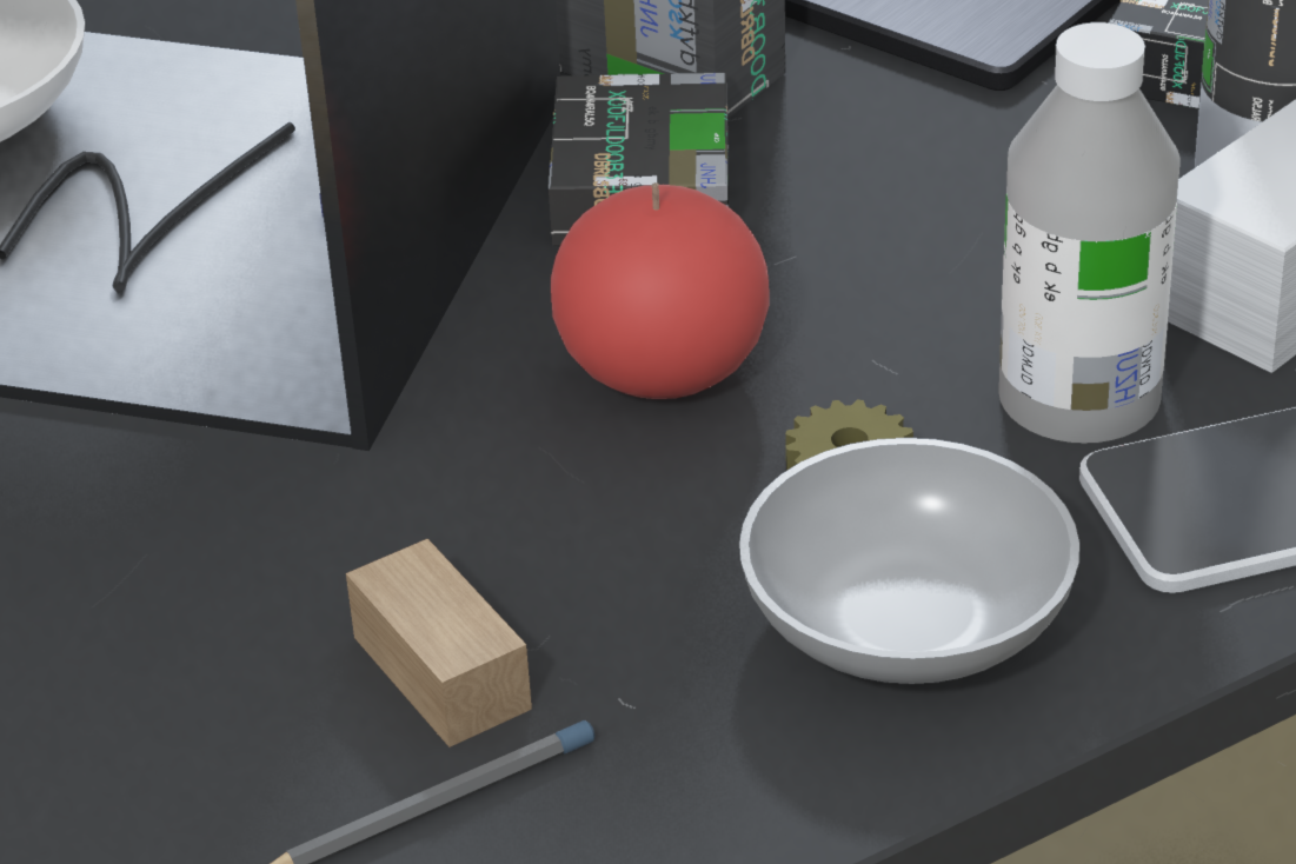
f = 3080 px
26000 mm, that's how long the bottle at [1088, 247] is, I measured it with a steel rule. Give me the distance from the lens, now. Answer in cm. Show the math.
26000 mm can't be right, so I'll go by the picture.
Real size: about 15.6 cm
Opposite edges: (1080, 442), (1100, 23)
Size in pixels = sqrt((1100 - 1080)^2 + (442 - 23)^2) = 419 px
Distance from the camera = focal length * real size / size in pixels = 3080 * 15.6 / 419 = 114.7 cm
